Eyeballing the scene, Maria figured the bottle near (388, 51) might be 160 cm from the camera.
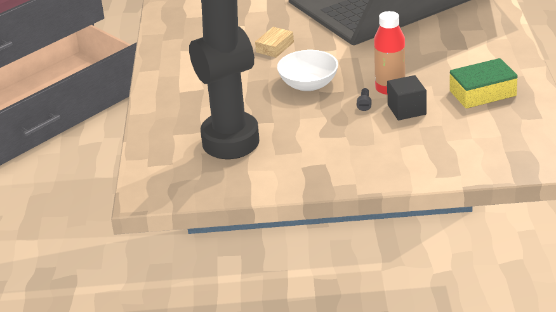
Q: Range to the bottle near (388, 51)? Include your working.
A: Physical span: about 10.7 cm
Edge pixels: (389, 11), (389, 80)
Span in the image = 80 - 11 = 69 px
Focal length: about 1130 px
Depth = focal length * physical span / span in the image = 1130 * 10.7 / 69 = 175.2 cm
